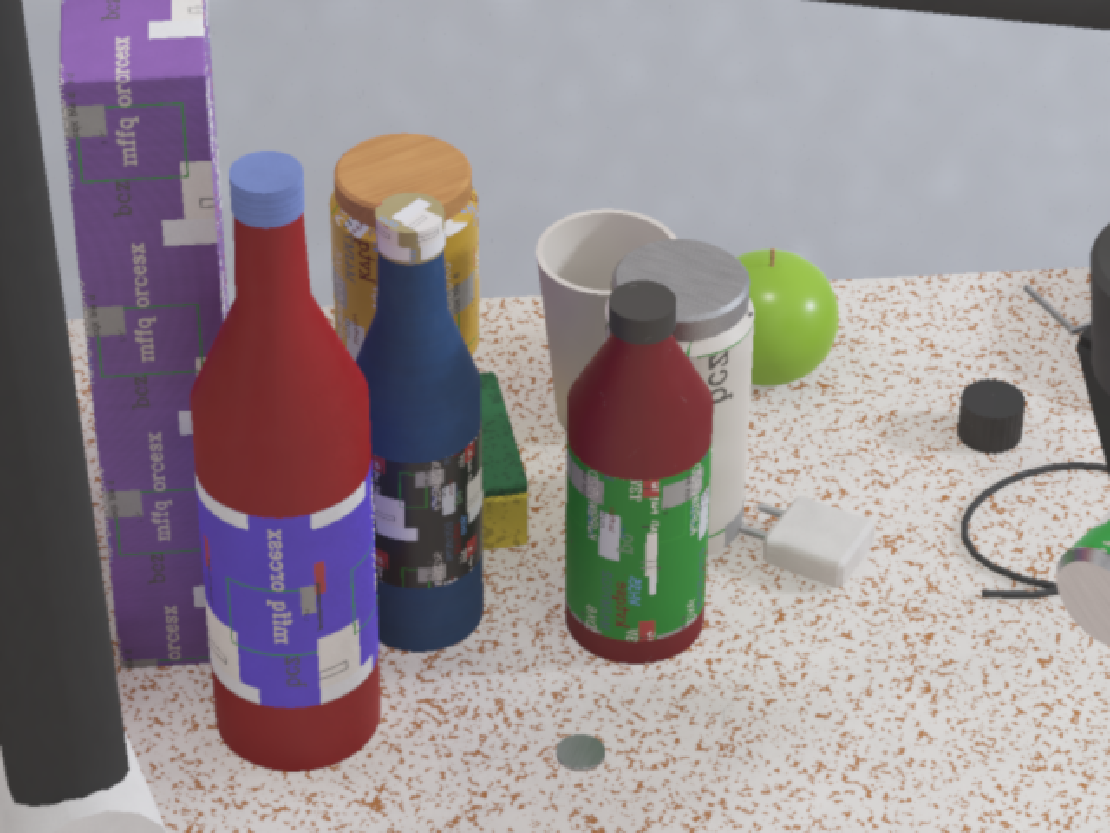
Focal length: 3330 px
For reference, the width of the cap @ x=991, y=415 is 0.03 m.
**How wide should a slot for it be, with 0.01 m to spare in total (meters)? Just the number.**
0.04

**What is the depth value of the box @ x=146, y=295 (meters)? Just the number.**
1.37

